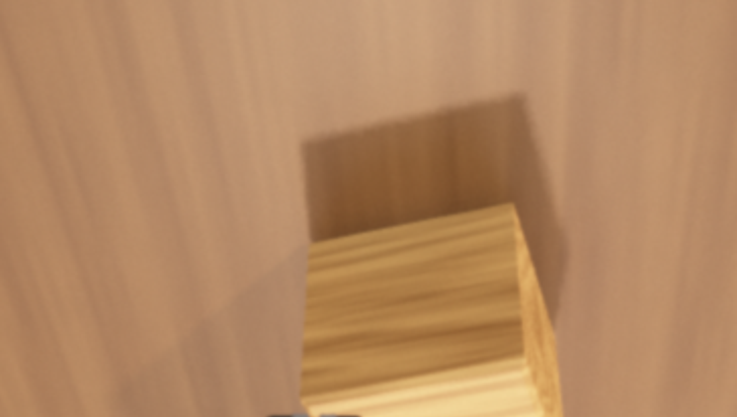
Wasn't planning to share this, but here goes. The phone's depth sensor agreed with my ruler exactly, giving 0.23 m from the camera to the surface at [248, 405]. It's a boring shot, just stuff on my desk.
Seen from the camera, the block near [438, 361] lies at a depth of 0.18 m.
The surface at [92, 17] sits 0.18 m from the camera.
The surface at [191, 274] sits 0.21 m from the camera.
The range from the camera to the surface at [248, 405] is 0.23 m.
